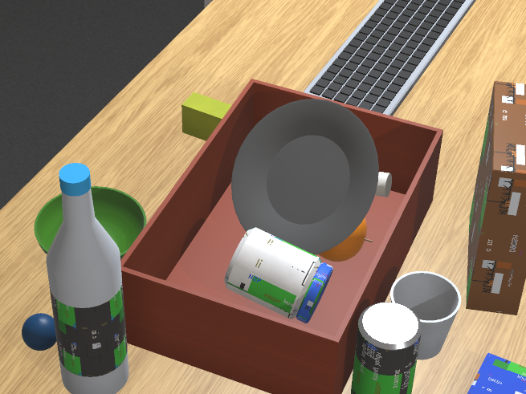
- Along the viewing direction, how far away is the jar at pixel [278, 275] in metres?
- 1.39 metres
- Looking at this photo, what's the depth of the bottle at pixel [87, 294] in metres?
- 1.24 metres
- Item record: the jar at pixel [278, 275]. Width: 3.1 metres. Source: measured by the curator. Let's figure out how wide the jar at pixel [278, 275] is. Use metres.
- That 3.1 metres doesn't fit this picture. I'd estimate 0.08 metres.
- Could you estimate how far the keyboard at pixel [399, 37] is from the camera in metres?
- 1.85 metres
